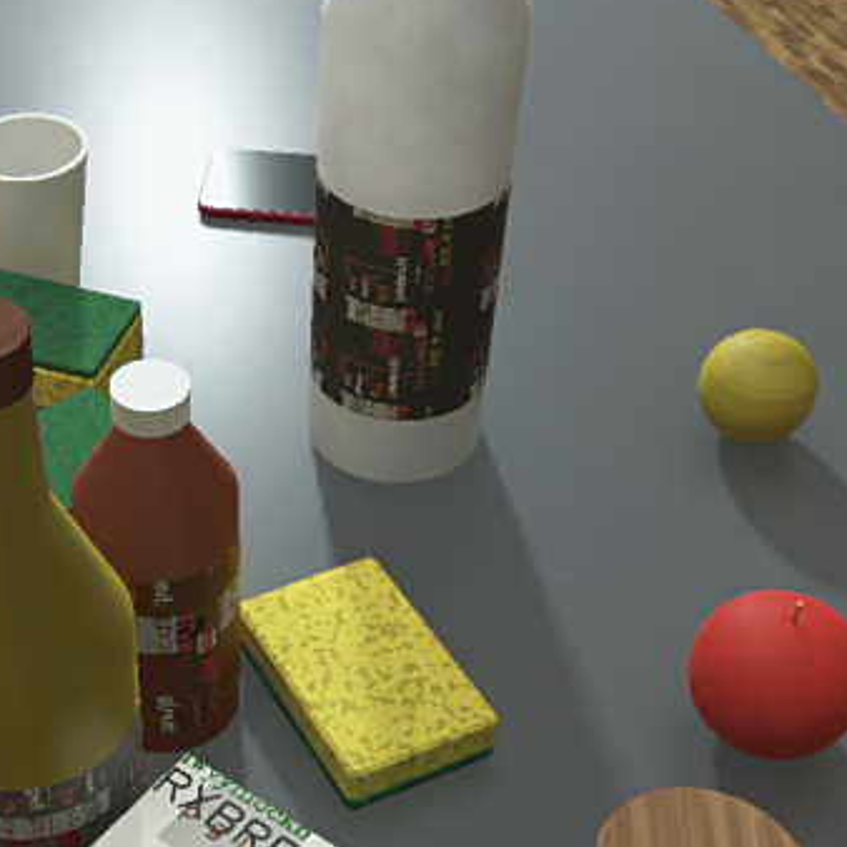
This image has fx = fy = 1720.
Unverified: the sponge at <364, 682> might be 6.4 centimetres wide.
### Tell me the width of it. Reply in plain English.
Edge to edge, the sponge at <364, 682> spans 7.4 centimetres.

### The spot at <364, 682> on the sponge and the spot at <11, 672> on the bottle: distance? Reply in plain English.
In the real scene, the spot at <364, 682> on the sponge and the spot at <11, 672> on the bottle are separated by 25.7 centimetres, point to point.

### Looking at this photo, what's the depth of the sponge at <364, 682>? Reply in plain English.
The distance from the camera to the sponge at <364, 682> is 72.7 centimetres.

